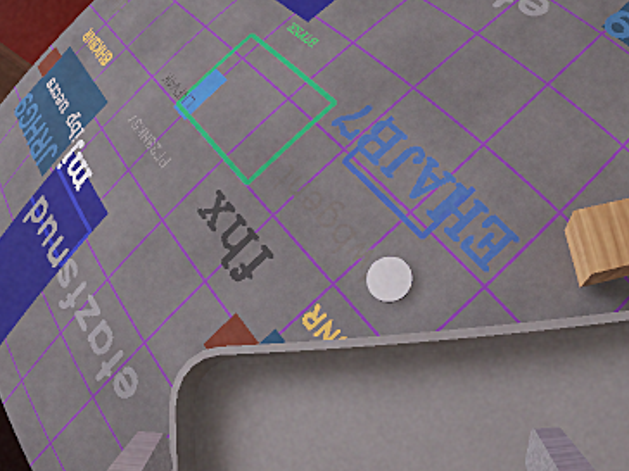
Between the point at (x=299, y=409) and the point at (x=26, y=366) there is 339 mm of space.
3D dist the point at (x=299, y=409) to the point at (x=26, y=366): 339 mm
